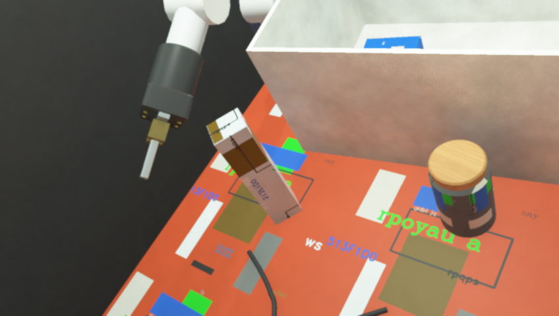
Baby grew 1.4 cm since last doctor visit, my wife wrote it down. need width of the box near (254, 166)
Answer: 4.7 cm
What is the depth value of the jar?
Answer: 54.1 cm
